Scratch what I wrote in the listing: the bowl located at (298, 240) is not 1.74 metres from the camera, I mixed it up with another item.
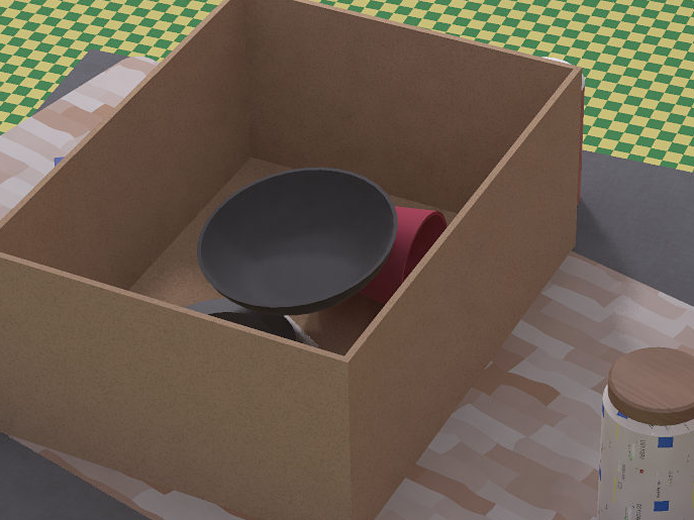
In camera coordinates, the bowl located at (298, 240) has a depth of 2.12 metres.
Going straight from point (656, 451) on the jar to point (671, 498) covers 0.04 metres.
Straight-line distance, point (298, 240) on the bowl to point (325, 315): 0.07 metres.
